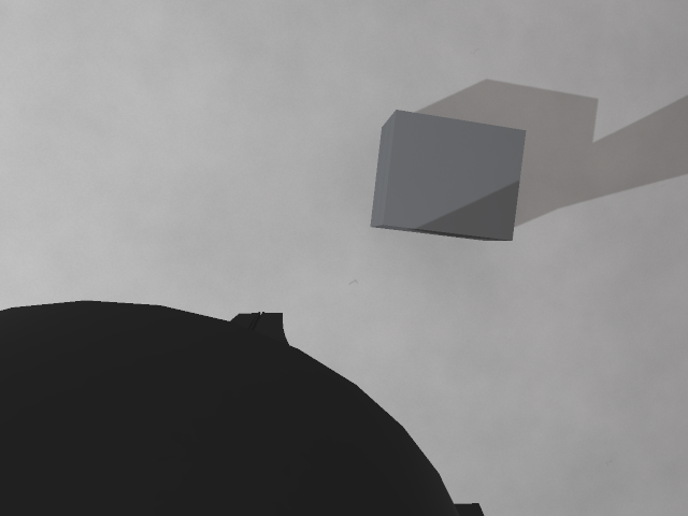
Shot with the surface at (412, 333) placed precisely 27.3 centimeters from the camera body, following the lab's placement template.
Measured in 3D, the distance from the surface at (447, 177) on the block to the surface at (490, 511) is 22.8 centimeters.
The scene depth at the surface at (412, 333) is 27.3 centimeters.
